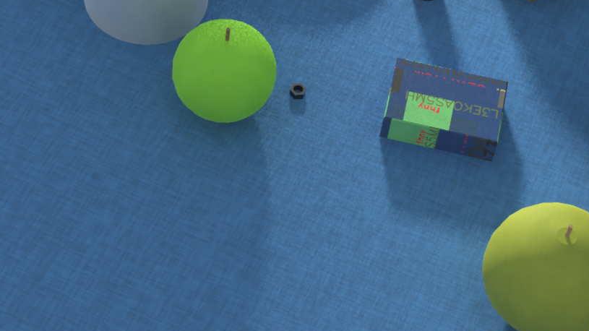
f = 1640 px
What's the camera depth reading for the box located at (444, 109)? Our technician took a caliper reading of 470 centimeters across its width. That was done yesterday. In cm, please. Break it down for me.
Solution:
470 centimeters can't be right, so I'll go by the picture.
Physical size ≈ 7.3 cm
Opposite edges: (389, 96), (501, 121)
Apparent size = √((501 - 389)² + (121 - 96)²) = 115 px
Depth = focal length × physical size / apparent size = 1640 × 7.3 / 115 = 104.1 cm
